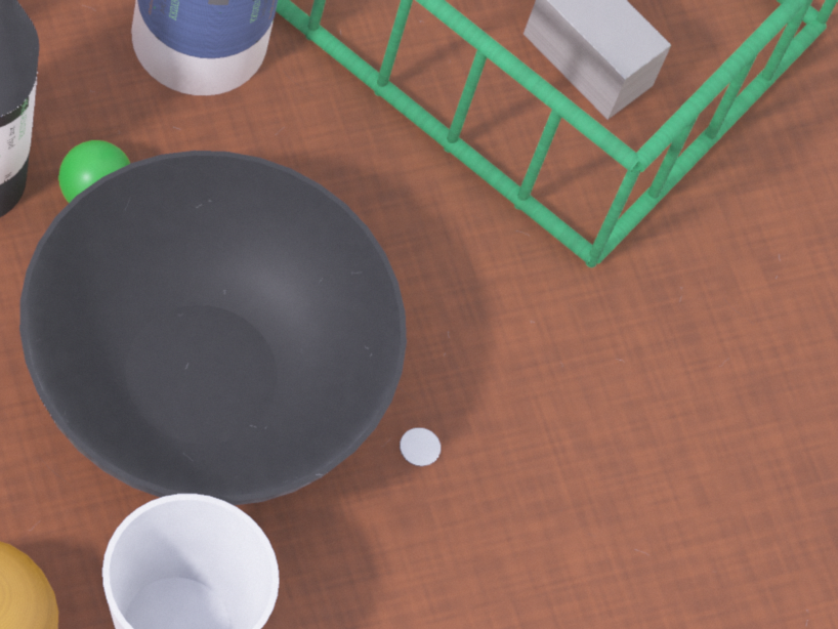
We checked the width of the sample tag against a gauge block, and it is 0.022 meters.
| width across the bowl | 0.2 meters |
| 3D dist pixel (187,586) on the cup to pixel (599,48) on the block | 0.38 meters |
